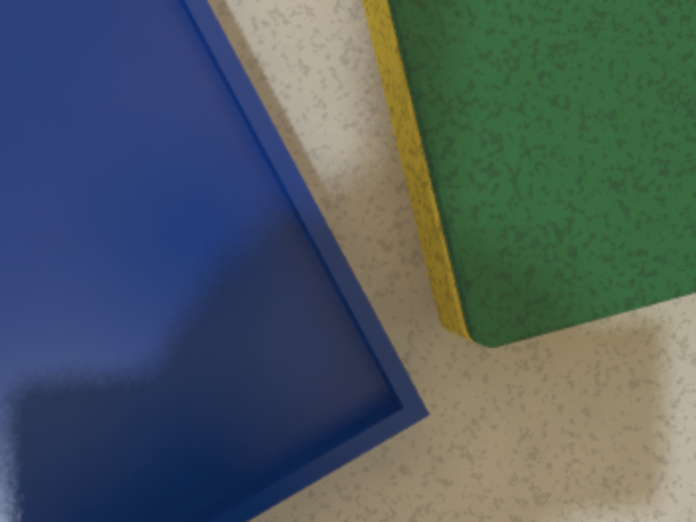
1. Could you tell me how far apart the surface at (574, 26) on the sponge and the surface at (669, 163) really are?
Approx. 0.03 m.
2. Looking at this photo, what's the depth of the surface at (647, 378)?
Approx. 0.193 m.
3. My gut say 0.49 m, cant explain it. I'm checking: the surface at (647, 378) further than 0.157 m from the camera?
Yes.
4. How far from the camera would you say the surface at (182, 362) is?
Approx. 0.174 m.
